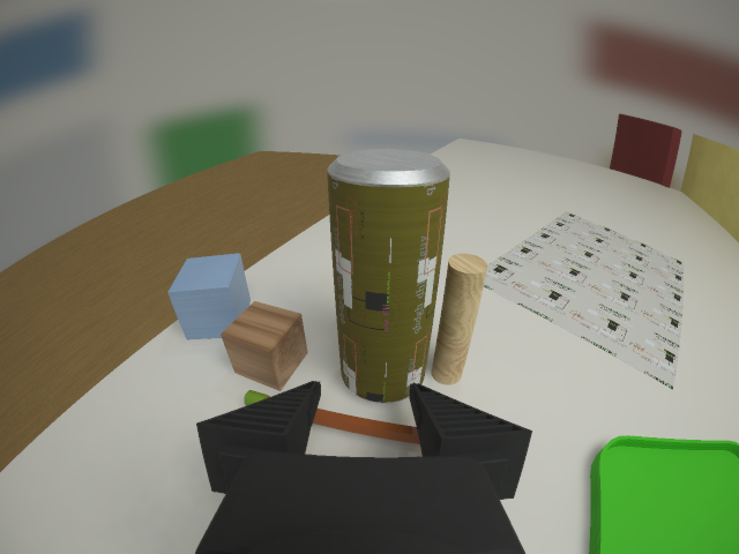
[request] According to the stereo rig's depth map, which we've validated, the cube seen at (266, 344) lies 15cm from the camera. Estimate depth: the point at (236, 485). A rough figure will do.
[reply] The depth is 6cm.
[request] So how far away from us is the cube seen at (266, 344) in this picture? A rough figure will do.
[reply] That's given as 15cm.
